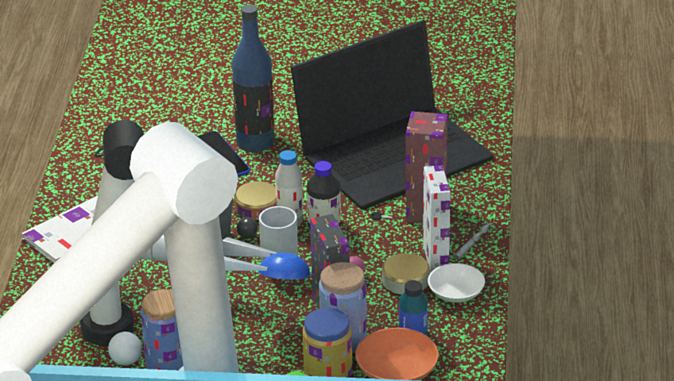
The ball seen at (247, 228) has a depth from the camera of 3.88 m.
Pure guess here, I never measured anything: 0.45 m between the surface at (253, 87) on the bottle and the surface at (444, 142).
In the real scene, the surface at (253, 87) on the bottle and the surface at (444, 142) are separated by 0.42 m, point to point.
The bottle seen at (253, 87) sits 4.04 m from the camera.
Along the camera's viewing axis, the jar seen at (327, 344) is 3.51 m out.
